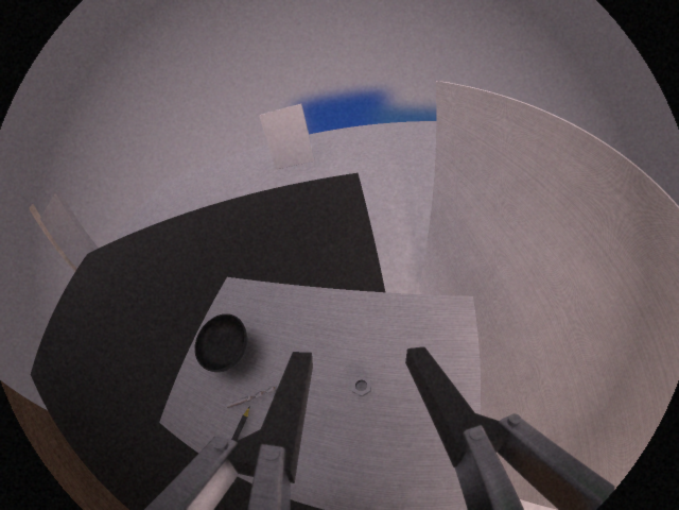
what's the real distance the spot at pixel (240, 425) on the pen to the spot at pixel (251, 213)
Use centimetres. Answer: ~58 cm
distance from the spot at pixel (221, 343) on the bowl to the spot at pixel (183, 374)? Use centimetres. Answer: ~11 cm
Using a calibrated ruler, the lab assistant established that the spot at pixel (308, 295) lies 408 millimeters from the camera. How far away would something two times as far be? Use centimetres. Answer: 81.6 cm
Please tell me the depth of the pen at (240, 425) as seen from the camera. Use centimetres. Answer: ~24.4 cm
